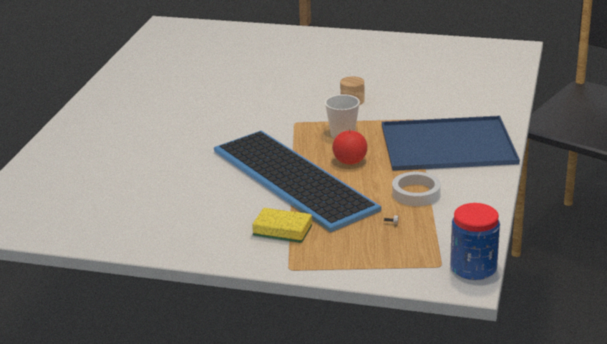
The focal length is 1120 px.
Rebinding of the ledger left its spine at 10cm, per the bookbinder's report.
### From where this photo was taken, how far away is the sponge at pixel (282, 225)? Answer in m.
Maybe 2.18 m.

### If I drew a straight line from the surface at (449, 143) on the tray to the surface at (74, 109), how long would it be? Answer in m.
Straight line: 0.92 m.

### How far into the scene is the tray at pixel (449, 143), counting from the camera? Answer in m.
Roughly 2.5 m from the viewpoint.

